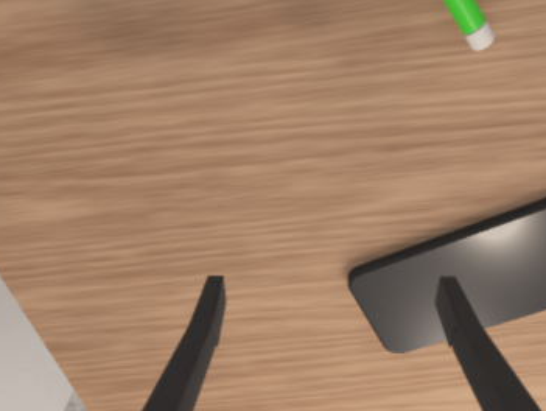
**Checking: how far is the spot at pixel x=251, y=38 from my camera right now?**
Estimated at 21.3 cm.

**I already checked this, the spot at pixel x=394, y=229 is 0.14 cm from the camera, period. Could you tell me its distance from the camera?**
It looks closer to 26.3 cm, so I'd double-check that 0.14 cm.

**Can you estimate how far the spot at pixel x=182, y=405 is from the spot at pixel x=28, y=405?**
Just about 62.5 cm.

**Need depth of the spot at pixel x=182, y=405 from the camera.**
I'd estimate 12.2 cm.

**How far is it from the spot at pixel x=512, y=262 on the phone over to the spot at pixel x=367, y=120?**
Close to 11.7 cm.

